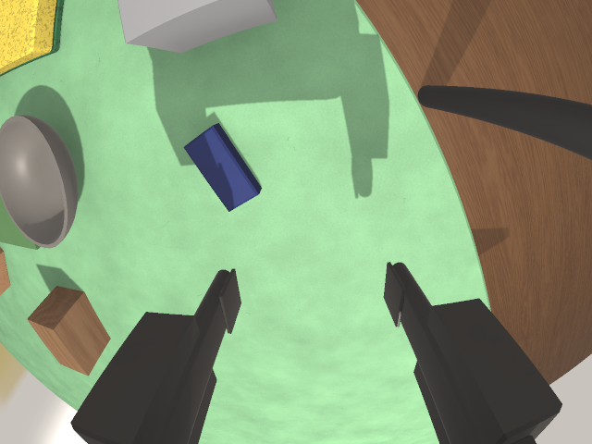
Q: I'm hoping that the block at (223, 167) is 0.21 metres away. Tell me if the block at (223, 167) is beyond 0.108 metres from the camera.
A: Yep
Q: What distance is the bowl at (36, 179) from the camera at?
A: ~0.146 metres
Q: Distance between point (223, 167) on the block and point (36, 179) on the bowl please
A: ~0.166 metres
